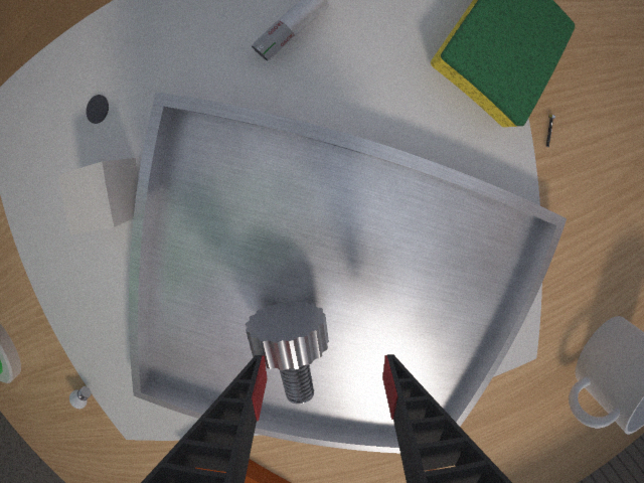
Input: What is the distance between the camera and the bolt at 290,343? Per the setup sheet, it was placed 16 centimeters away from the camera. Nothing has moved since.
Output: 16 centimeters
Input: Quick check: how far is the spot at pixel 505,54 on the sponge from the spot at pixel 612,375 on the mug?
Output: roughly 28.1 centimeters
